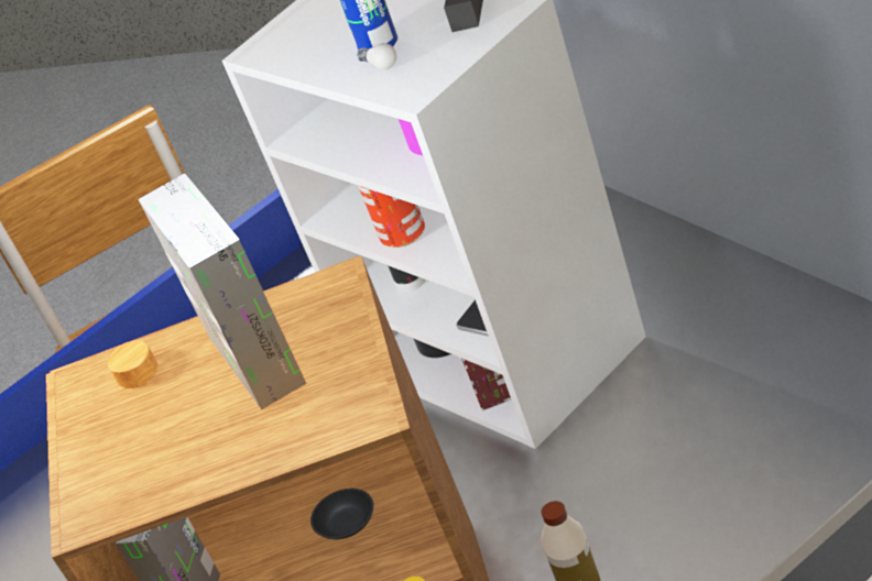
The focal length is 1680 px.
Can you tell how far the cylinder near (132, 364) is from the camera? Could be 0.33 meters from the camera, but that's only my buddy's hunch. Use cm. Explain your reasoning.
Real size ≈ 5.0 cm
Edges: (113, 374), (152, 353)
Size in the image = sqrt((152 - 113)^2 + (374 - 353)^2) = 44 px
Distance from the camera = focal length * real size / size in the image = 1680 * 5.0 / 44 = 190.9 cm
